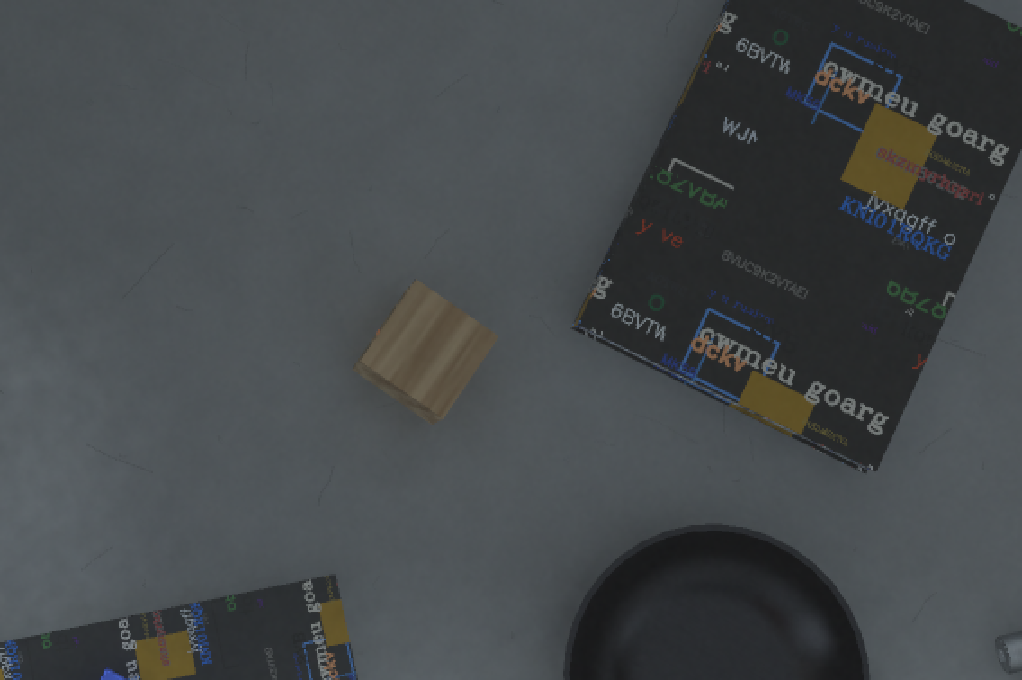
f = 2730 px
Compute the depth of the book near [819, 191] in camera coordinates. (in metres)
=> 1.3
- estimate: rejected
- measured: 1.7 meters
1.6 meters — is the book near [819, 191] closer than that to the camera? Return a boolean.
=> False
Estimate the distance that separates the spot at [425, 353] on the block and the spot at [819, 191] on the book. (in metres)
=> 0.3
